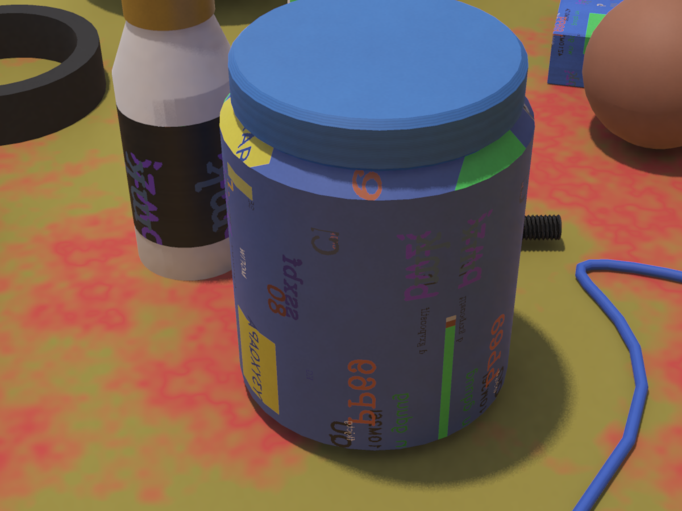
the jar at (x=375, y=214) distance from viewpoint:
27.4 centimetres.
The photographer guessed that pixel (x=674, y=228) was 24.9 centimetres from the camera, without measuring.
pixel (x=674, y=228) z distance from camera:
42.5 centimetres.
